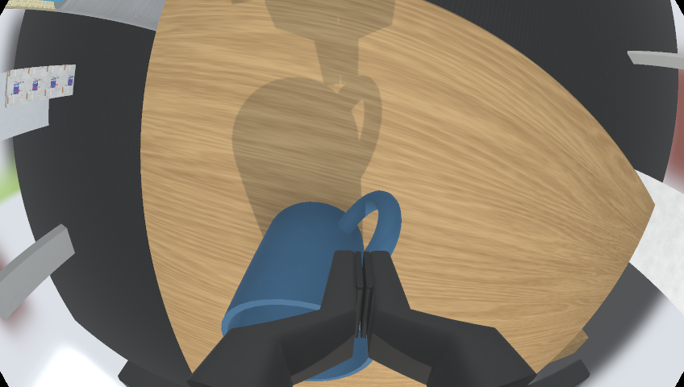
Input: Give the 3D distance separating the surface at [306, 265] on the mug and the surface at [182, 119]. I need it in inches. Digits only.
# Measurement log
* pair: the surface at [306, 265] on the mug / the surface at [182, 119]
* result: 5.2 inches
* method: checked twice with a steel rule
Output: 5.2
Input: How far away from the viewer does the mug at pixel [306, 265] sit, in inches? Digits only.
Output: 3.8
